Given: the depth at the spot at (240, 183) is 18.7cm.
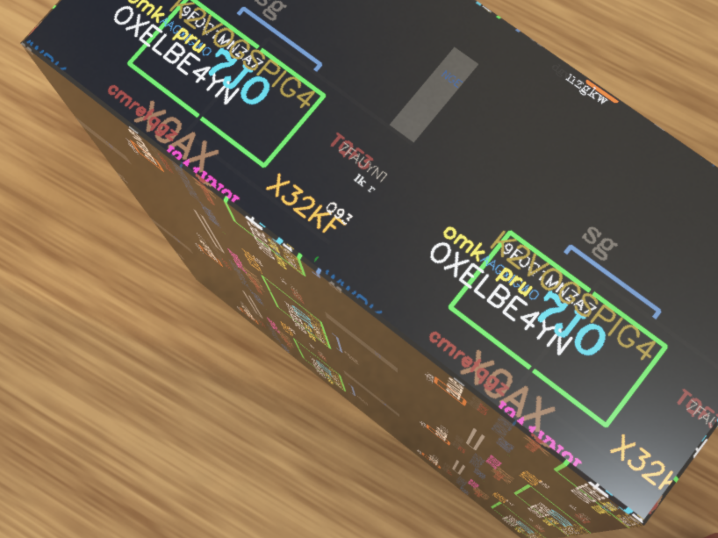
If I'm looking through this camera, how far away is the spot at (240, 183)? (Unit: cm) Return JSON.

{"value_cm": 18.7}

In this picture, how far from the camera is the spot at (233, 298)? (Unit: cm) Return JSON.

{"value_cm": 32.9}

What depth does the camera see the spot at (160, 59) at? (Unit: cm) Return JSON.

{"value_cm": 19.3}

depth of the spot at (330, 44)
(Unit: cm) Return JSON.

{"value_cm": 19.3}

